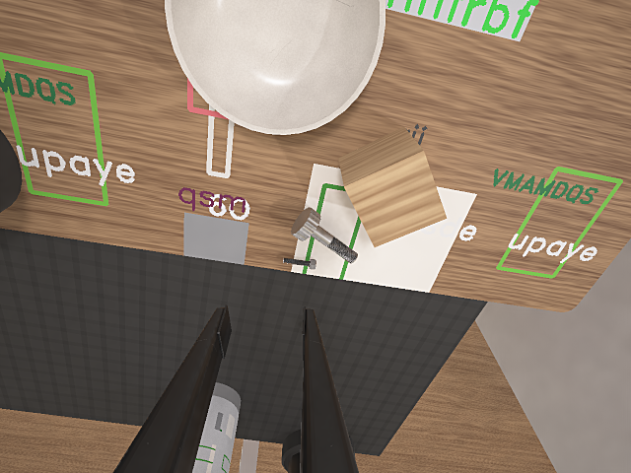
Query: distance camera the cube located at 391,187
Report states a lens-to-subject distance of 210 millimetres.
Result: 210 millimetres.
